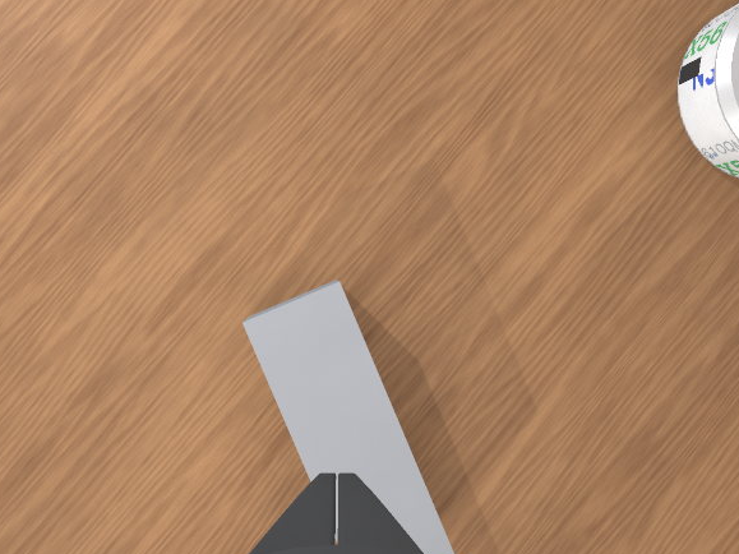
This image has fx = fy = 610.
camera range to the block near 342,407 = 249 millimetres
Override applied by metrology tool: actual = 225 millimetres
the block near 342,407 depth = 225 millimetres
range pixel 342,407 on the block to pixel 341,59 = 141 millimetres
